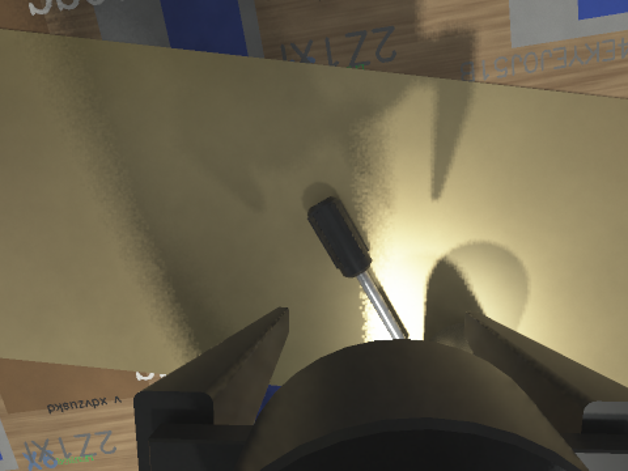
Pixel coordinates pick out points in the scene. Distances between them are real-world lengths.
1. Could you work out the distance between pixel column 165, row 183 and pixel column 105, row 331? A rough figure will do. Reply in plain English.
It comes to 5 inches.
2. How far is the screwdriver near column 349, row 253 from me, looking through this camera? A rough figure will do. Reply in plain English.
It's 9 inches away.
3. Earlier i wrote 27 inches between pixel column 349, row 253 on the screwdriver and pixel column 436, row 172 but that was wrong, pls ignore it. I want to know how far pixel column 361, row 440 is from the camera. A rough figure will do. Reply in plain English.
2 inches, roughly.
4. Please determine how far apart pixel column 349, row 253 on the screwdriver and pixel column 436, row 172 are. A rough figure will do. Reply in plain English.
roughly 3 inches
